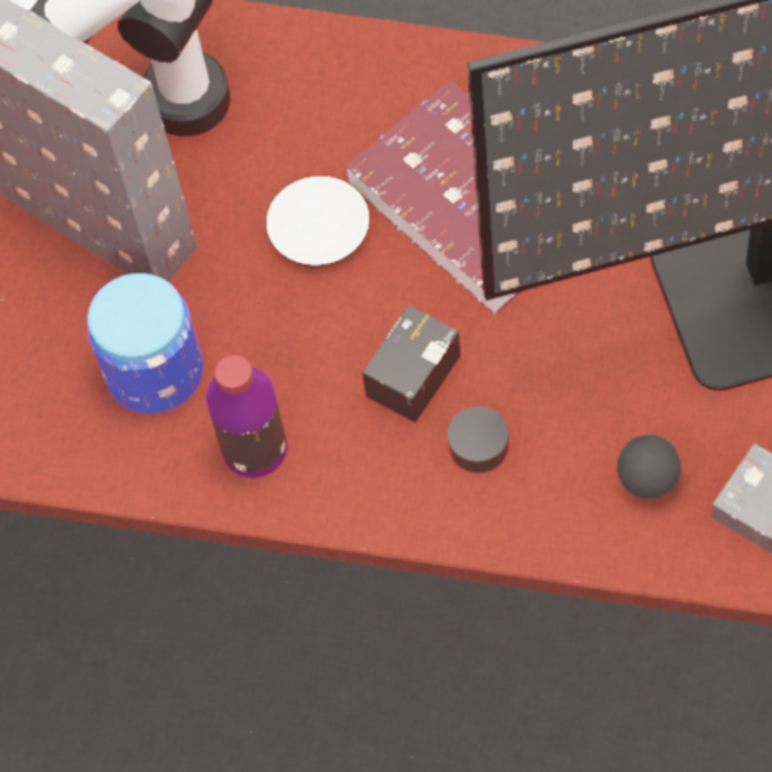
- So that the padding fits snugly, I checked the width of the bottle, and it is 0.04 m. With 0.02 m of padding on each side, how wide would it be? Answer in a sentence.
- It works out to 0.08 m.
